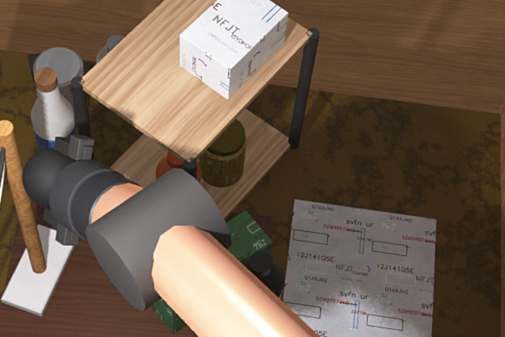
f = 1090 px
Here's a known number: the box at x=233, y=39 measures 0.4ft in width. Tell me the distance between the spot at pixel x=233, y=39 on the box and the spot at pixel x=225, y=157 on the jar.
0.8ft.

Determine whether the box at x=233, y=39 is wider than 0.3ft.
Yes.

